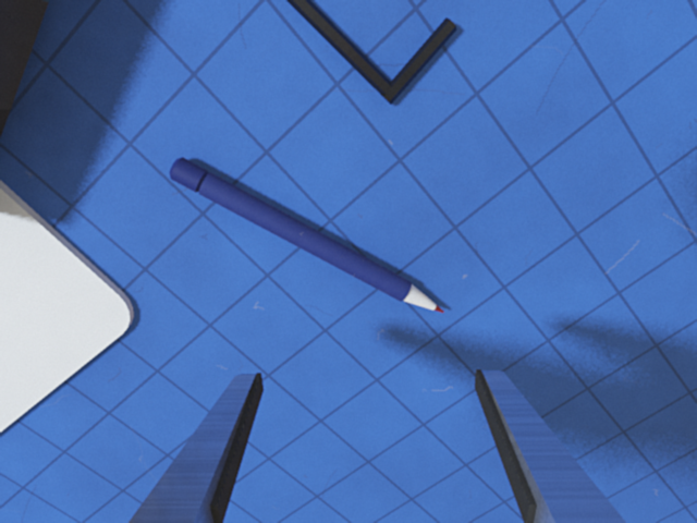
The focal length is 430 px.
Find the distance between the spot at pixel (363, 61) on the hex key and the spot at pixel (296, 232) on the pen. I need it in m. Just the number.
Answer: 0.052
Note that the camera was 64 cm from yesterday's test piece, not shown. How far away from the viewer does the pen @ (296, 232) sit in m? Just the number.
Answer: 0.13
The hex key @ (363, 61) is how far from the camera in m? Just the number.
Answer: 0.116
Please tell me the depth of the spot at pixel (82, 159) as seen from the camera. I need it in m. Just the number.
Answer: 0.128
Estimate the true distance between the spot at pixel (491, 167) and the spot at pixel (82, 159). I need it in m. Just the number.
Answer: 0.125
